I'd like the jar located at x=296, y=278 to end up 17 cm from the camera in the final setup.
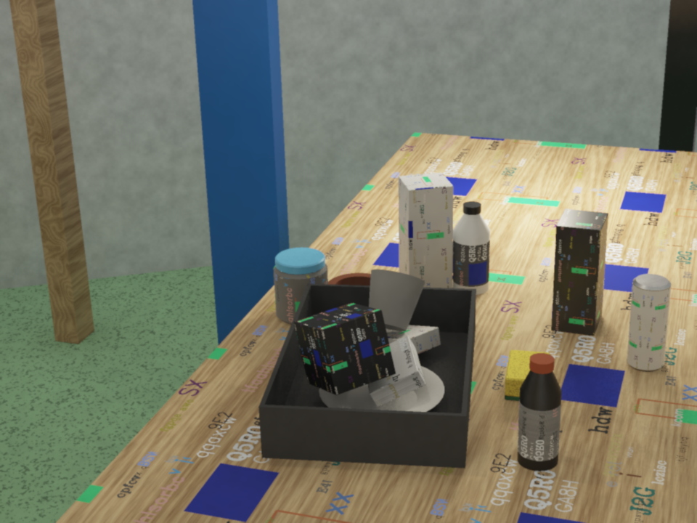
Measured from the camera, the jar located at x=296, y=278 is 184 cm away.
